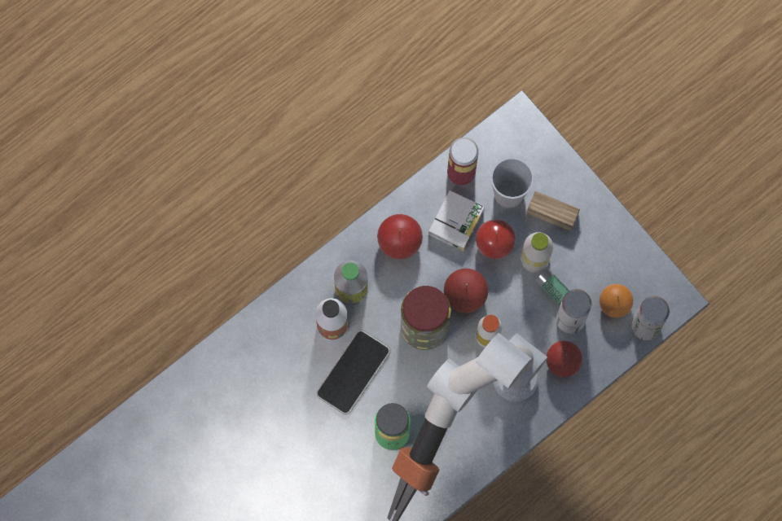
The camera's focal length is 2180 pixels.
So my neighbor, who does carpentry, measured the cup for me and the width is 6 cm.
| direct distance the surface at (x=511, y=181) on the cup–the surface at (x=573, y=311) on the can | 25 cm |
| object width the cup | 6 cm |
